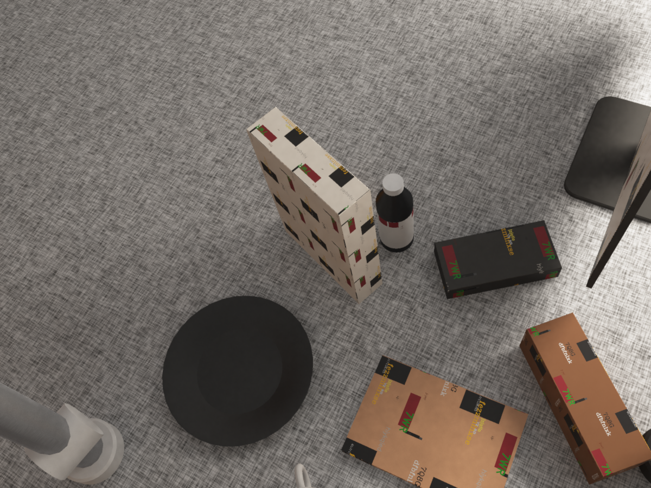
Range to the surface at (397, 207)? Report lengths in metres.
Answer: I'd say 0.941 metres.
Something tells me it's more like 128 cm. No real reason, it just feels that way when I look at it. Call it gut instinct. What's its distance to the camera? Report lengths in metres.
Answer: Depth: 0.941 metres.
